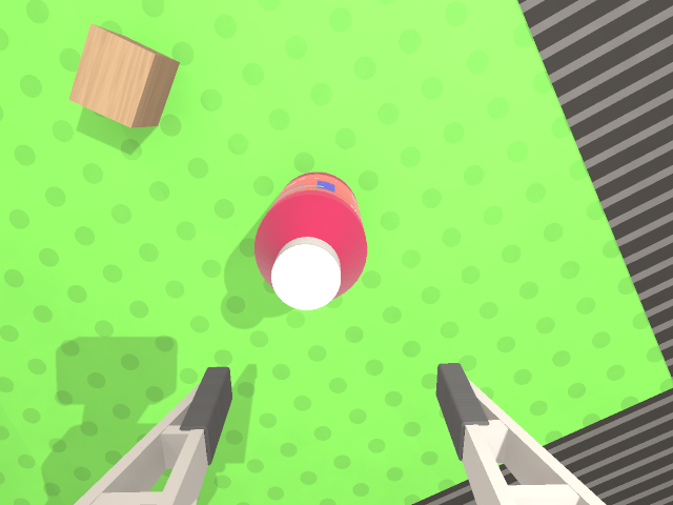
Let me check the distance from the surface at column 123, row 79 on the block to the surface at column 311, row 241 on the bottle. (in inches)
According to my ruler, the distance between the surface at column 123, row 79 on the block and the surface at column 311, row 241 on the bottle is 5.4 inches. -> 5.4
